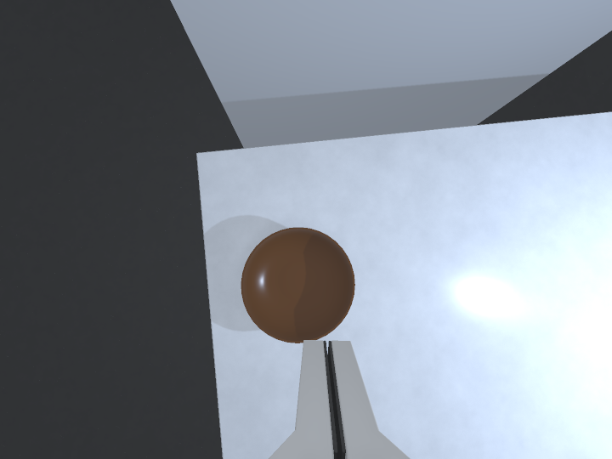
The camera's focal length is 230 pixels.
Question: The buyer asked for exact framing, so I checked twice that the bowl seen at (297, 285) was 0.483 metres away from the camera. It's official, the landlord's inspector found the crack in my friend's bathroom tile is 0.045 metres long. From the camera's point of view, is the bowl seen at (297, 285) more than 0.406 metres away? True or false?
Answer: True.

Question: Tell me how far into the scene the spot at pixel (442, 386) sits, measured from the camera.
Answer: Depth: 0.481 metres.

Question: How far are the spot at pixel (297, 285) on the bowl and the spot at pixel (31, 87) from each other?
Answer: I get 2.576 metres.

